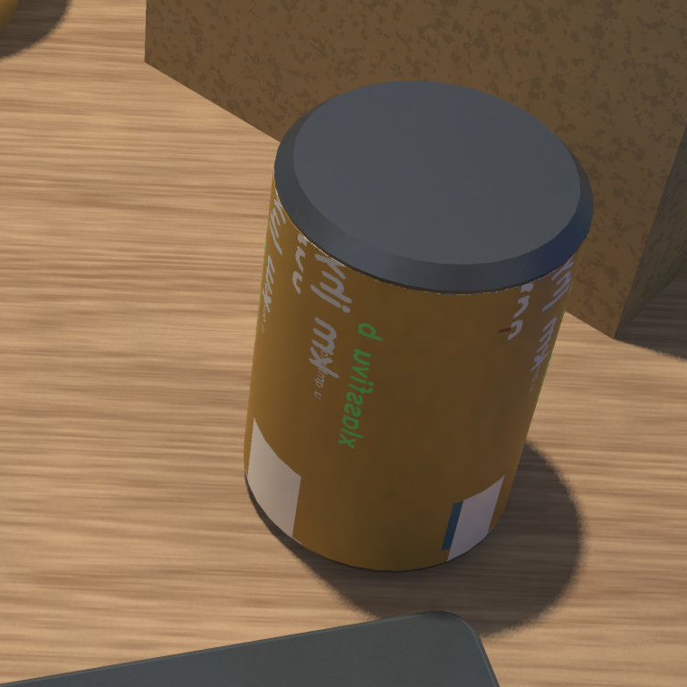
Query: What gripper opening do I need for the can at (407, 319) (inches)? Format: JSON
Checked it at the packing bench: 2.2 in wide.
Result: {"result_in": 2.2}
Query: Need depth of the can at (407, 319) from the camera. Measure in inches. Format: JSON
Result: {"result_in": 10.3}
